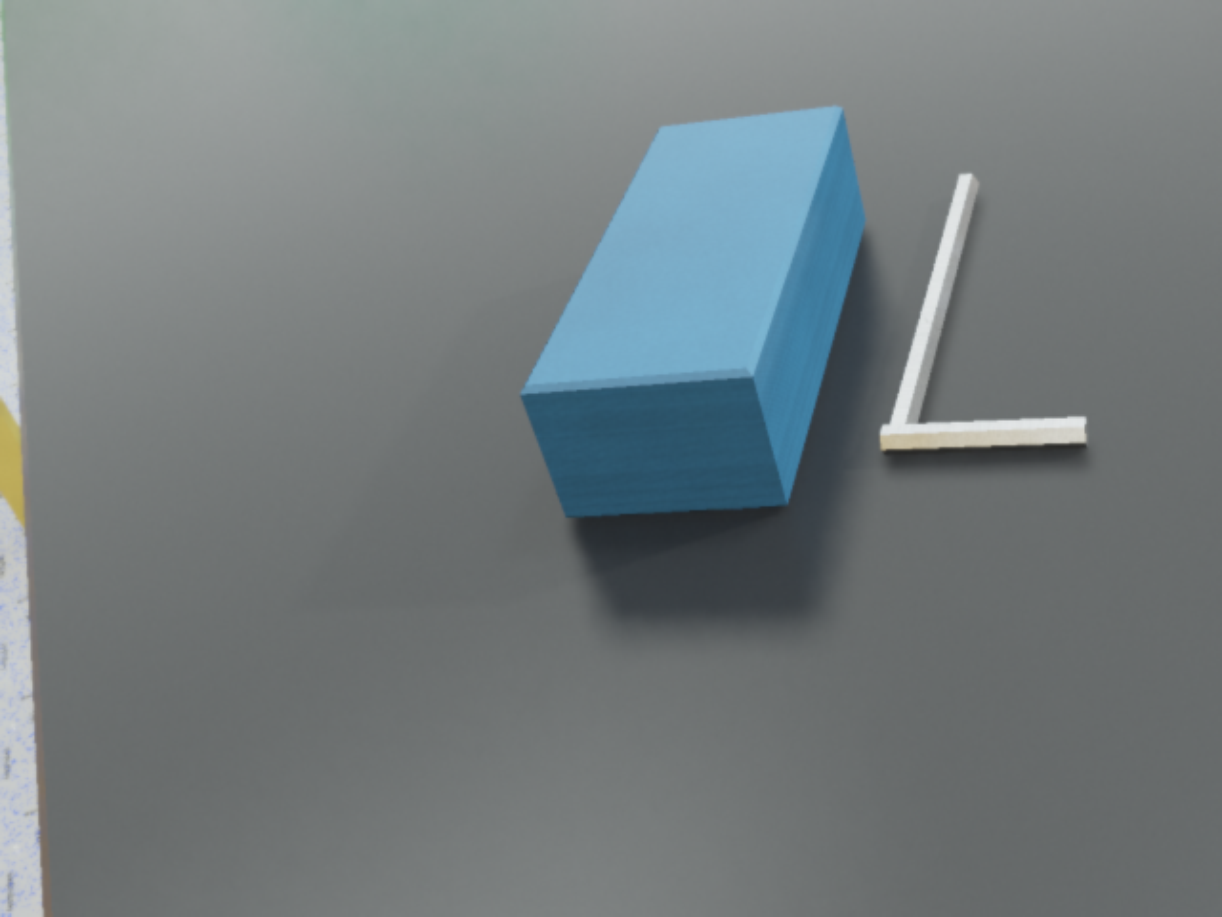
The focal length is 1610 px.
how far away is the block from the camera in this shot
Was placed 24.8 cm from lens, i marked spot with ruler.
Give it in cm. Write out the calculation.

Depth = 24.8 cm (given)
So the depth is 24.8 cm.
